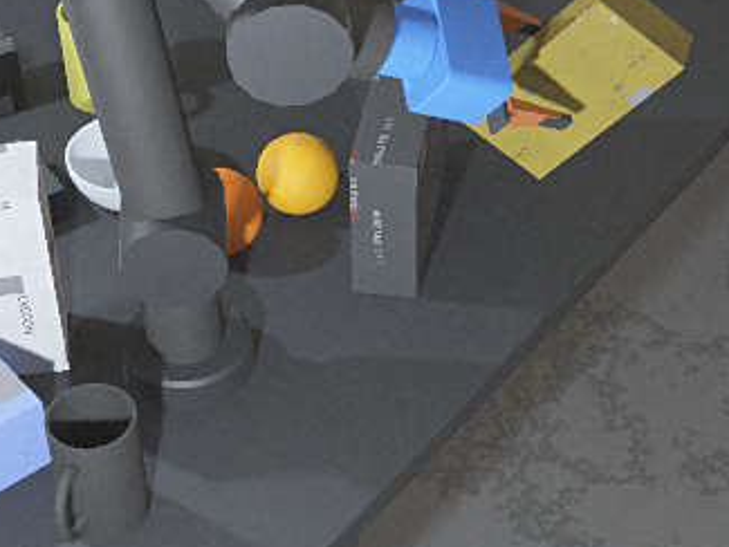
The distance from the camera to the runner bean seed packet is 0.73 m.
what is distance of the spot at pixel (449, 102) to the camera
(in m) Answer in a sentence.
I'd say 1.4 m.
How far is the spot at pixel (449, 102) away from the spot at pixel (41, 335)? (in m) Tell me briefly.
Just about 0.45 m.
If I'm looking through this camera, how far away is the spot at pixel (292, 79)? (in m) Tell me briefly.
Maybe 1.33 m.
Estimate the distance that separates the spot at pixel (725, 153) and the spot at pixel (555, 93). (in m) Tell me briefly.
1.83 m
